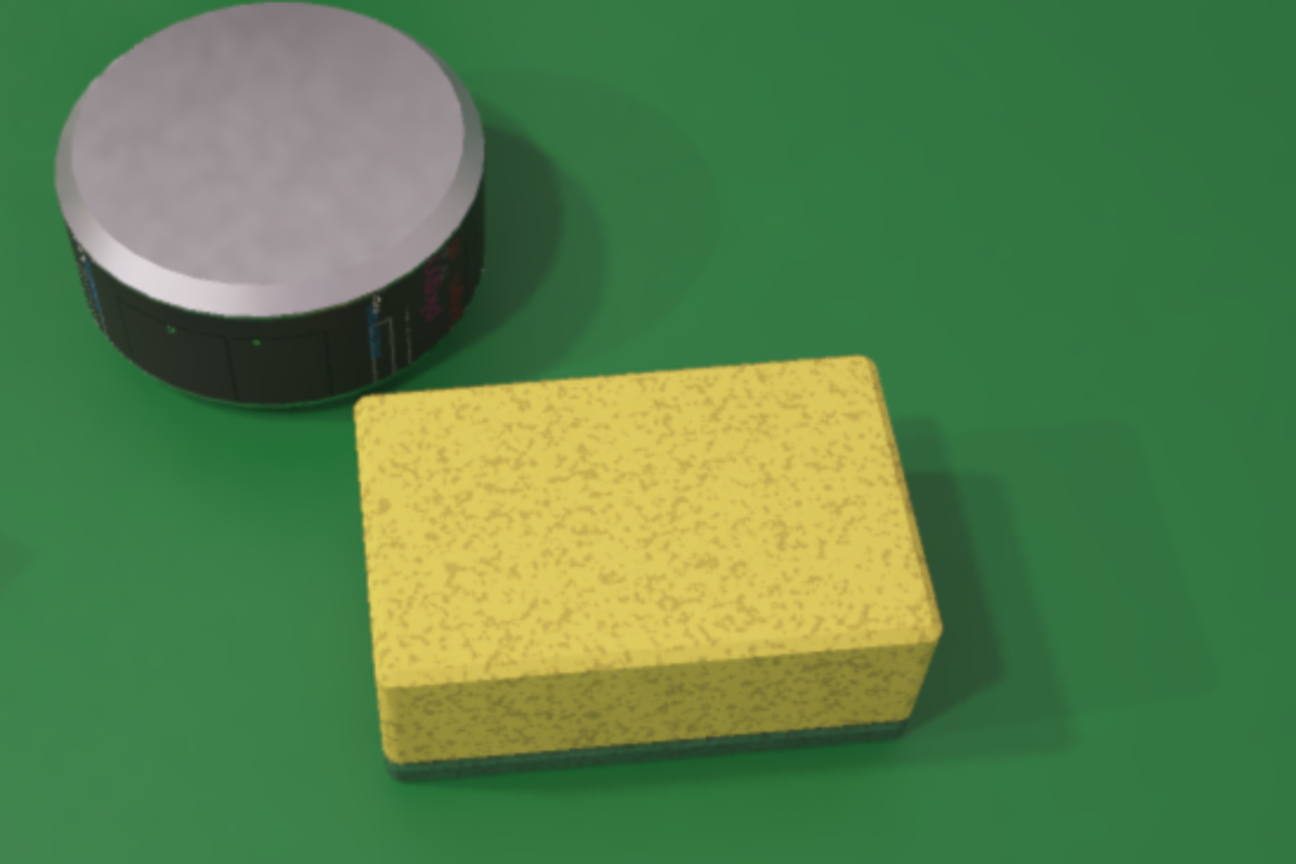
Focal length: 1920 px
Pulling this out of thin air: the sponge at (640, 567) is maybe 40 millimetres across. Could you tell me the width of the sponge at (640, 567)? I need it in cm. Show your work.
Depth ≈ 32.2 cm
Edge pixels: (368, 590), (919, 544)
Span in the image = √((919 - 368)² + (590 - 544)²) = 553 px
True span = depth · span in the image / focal length = 32.2 · 553 / 1920 = 9.3 cm
